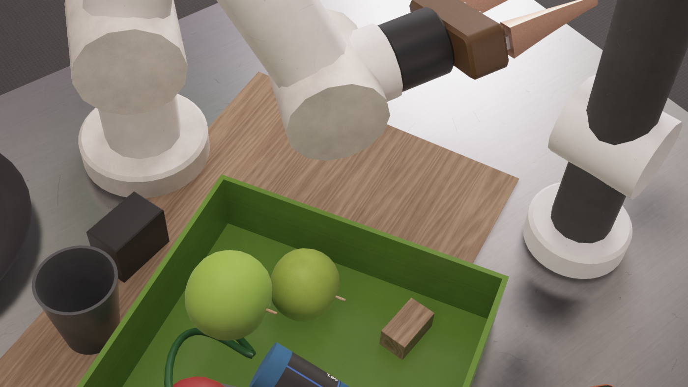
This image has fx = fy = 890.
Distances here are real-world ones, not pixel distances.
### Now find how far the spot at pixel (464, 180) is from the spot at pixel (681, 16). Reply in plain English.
Straight line: 37.7 centimeters.

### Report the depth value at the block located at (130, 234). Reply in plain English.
About 86.3 centimeters from the camera.

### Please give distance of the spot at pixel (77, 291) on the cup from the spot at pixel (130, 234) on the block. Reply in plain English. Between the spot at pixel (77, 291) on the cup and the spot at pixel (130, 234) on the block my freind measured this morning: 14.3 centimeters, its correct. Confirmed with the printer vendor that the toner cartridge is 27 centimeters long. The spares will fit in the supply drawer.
14.3 centimeters

